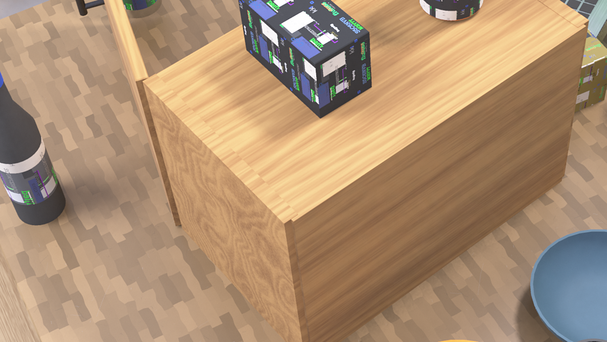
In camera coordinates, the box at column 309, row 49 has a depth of 40.7 inches.
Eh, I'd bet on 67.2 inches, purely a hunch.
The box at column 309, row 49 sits 40.7 inches from the camera.
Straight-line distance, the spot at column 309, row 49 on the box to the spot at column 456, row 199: 10.1 inches.
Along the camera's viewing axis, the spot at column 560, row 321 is 47 inches out.
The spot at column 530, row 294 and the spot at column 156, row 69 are 23.1 inches apart.
